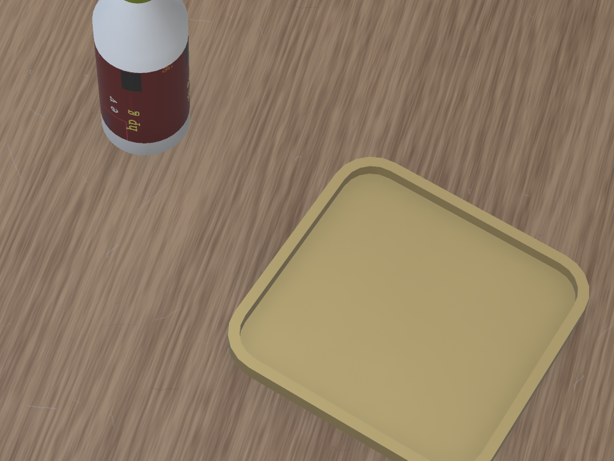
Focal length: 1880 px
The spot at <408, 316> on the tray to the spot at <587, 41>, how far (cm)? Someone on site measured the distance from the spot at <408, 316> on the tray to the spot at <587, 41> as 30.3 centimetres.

30.3 centimetres.

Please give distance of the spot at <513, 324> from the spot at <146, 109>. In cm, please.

Approx. 32 centimetres.

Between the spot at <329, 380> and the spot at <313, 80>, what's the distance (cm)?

Approx. 26.9 centimetres.

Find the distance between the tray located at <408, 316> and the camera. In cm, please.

Approx. 140.8 centimetres.

